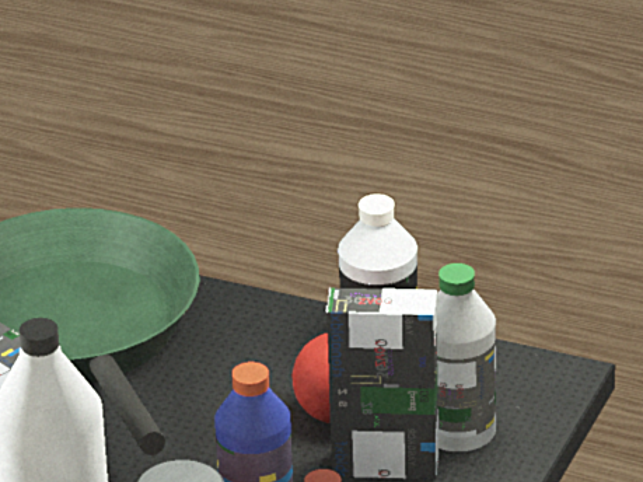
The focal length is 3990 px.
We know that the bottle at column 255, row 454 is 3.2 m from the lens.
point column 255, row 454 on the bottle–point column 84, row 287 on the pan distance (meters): 0.4
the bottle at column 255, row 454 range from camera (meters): 3.2
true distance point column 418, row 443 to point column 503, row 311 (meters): 1.8
